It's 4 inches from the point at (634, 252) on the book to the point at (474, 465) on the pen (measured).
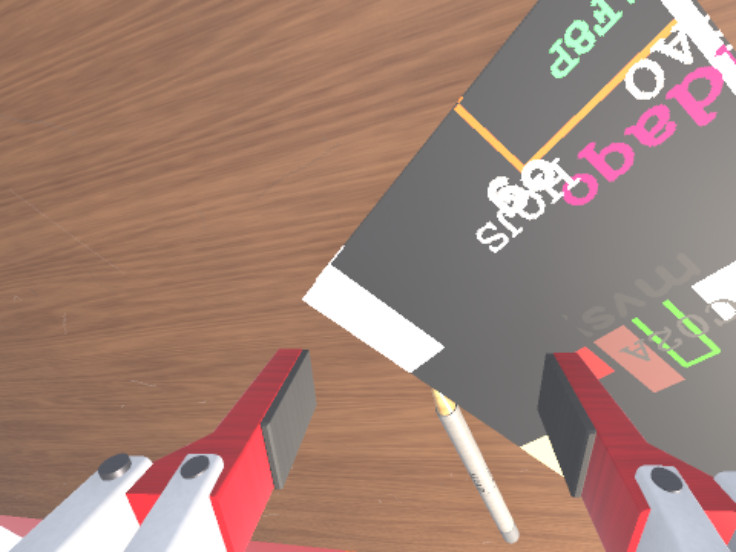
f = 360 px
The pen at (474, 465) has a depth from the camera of 5 inches.
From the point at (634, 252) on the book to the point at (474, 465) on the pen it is 4 inches.
